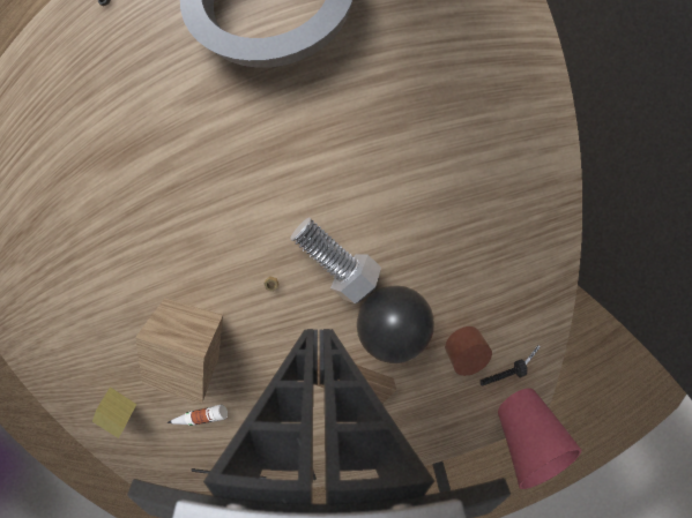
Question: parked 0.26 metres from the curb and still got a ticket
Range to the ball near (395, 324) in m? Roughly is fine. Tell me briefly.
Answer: Its depth is about 0.19 metres.

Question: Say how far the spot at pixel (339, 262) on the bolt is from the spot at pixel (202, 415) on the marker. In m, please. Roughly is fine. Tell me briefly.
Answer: About 0.23 metres, straight-line.

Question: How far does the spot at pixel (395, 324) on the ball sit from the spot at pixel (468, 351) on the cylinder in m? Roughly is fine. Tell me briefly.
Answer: Approximately 0.1 metres.

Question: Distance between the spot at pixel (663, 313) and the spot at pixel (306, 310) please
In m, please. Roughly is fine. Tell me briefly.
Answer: Somewhere around 0.6 metres.

